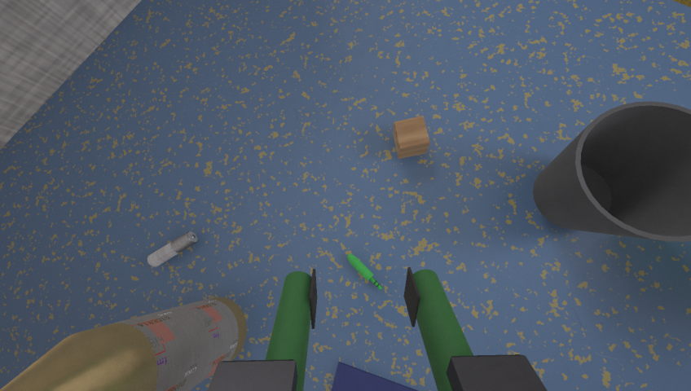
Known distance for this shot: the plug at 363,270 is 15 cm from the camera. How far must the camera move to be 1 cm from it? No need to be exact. 14 cm
